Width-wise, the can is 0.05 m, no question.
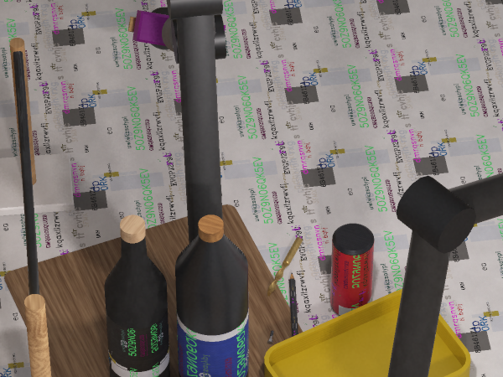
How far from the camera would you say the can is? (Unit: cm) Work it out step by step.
Physical span = 5.0 cm (your figure)
Opposite edges: (331, 268), (372, 270)
Span in pixels = sqrt((372 - 331)**2 + (270 - 268)**2) = 41 px
Focal length ~ 2950 px
Distance = focal length * physical span / span in pixels = 2950 * 5.0 / 41 = 359.8 cm
